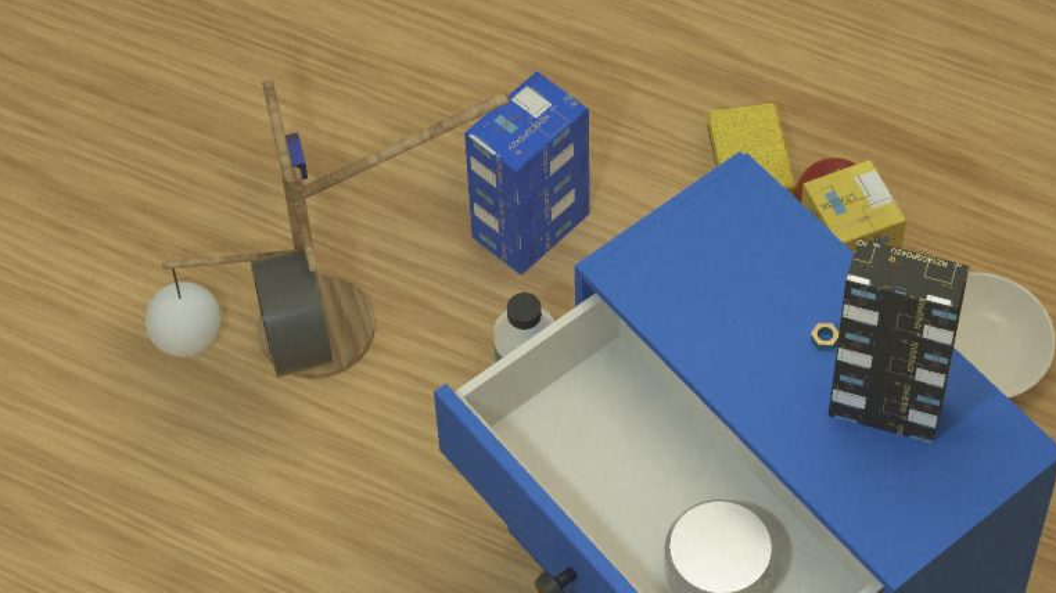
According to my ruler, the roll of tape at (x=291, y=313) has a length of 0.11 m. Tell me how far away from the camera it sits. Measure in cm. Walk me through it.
Physical size ≈ 11.0 cm (given)
Opposite edges: (278, 253), (305, 371)
Apparent size = √((305 - 278)² + (371 - 253)²) = 121 px
Focal length ≈ 2640 px
Depth = focal length · physical size / apparent size = 2640 · 11.0 / 121 = 240.0 cm
